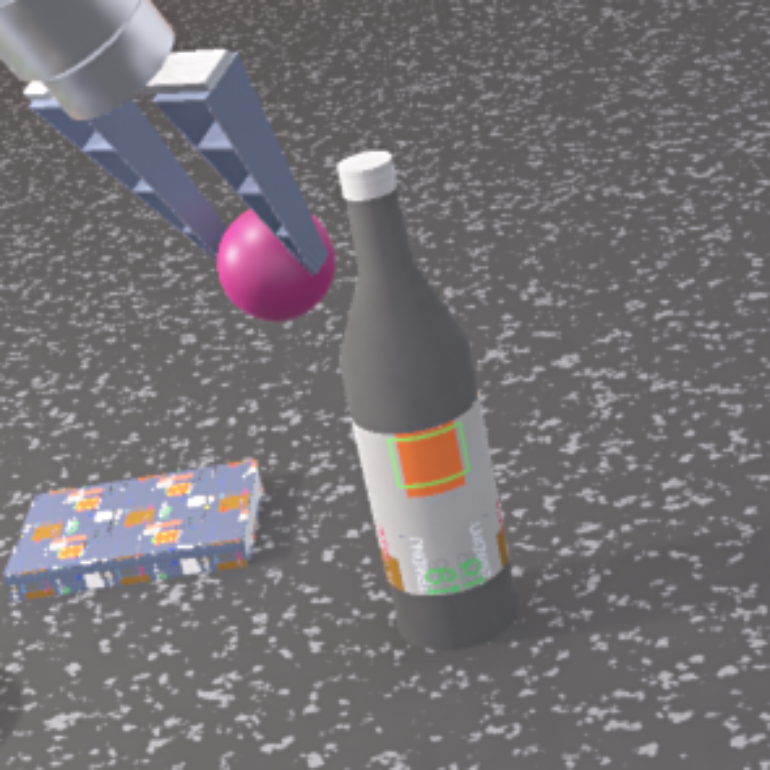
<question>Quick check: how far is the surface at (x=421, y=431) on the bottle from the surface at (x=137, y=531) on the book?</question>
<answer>0.316 meters.</answer>
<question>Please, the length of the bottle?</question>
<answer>0.305 meters.</answer>
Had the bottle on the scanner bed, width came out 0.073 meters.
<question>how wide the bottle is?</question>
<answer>0.073 meters.</answer>
